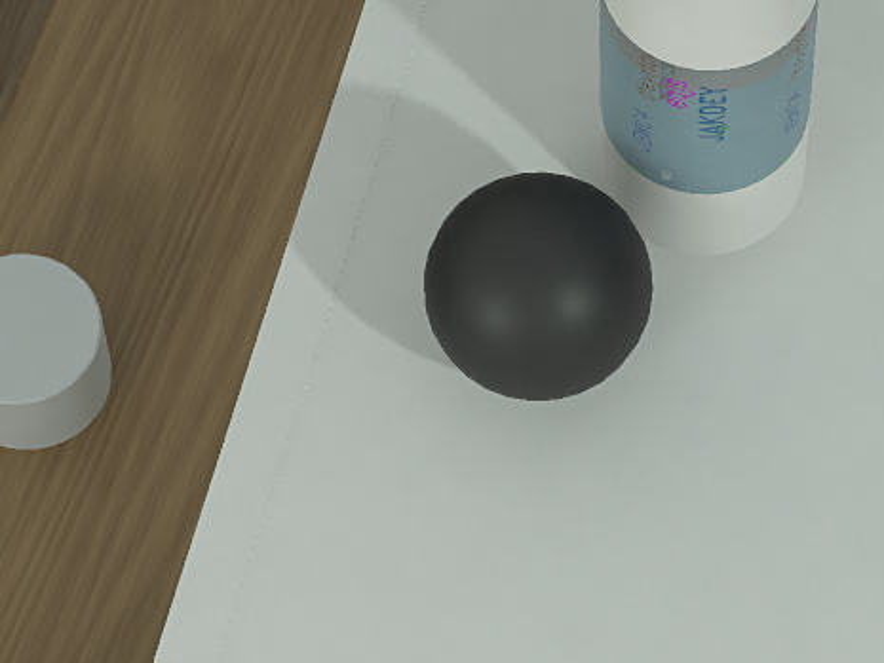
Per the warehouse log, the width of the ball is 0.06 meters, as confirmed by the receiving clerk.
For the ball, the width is 0.06 meters.
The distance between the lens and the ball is 1.33 meters.
